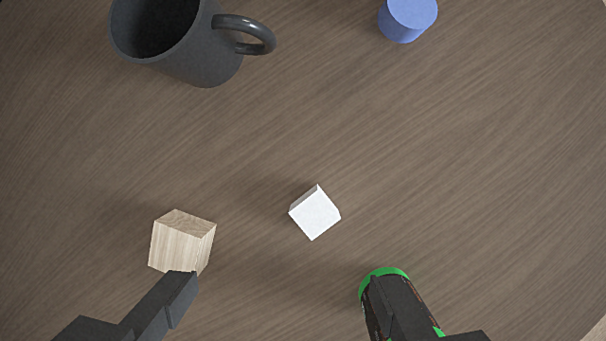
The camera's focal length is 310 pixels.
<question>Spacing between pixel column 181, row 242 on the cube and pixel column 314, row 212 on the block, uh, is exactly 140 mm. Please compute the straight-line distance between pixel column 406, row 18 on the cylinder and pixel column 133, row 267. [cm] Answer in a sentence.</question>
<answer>It comes to 44 centimeters.</answer>
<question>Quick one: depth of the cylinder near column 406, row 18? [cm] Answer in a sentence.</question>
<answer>It's 26.4 centimeters away.</answer>
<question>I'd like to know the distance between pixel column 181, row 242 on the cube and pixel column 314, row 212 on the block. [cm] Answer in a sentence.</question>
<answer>I get 14 centimeters.</answer>
